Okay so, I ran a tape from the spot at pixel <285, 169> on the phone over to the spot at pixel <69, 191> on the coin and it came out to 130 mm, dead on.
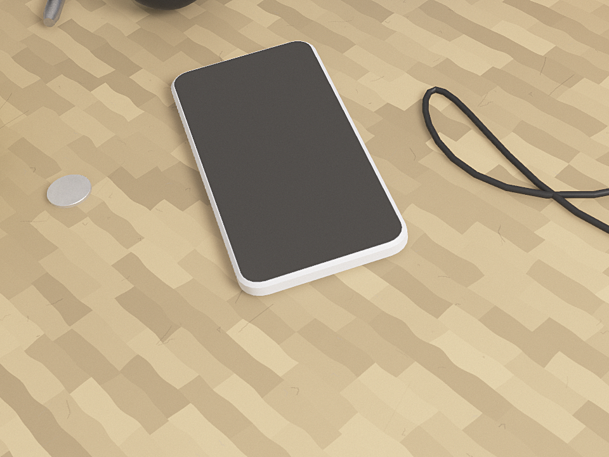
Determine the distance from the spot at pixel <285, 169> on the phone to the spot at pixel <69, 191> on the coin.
130 mm
